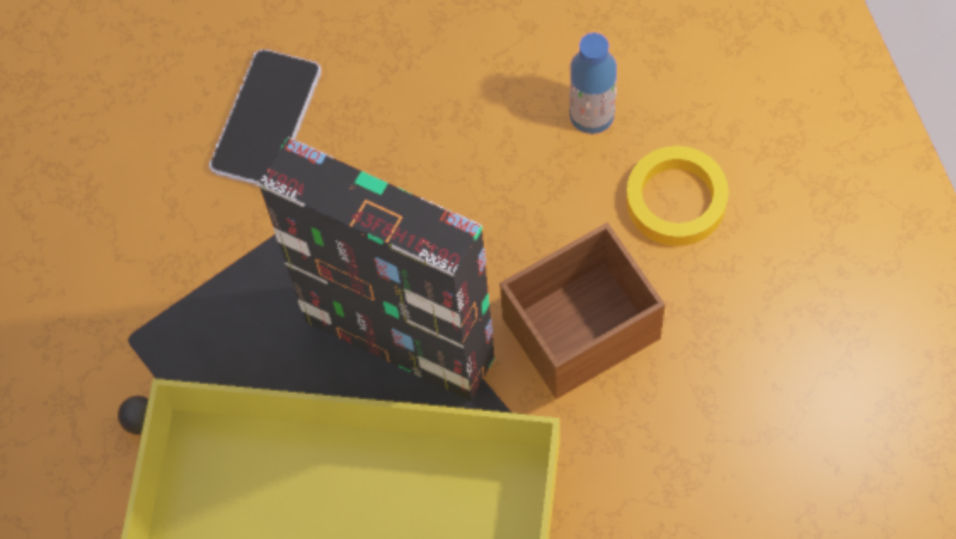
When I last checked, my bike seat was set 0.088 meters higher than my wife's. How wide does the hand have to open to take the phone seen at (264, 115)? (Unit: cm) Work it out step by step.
Distance ~ 190.4 cm
Endpoints: (234, 105), (298, 131)
Apparent size = sqrt((298 - 234)**2 + (131 - 105)**2) = 69 px
Focal length ~ 1760 px
Actual size = distance * apparent size / focal length = 190.4 * 69 / 1760 = 7.5 cm
